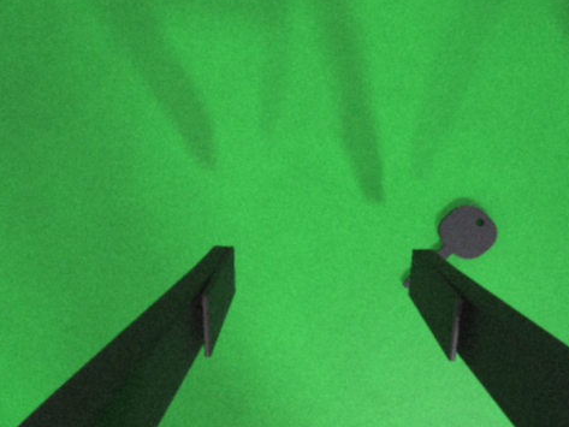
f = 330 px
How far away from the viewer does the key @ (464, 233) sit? About 0.164 m.
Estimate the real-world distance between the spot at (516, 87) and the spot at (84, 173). They're about 0.253 m apart.
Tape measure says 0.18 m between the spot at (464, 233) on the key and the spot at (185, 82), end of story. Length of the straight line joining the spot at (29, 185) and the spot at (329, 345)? It comes to 0.222 m.
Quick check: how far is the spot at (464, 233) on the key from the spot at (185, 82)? It's 0.18 m, as stated.
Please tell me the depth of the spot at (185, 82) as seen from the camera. The depth is 0.202 m.
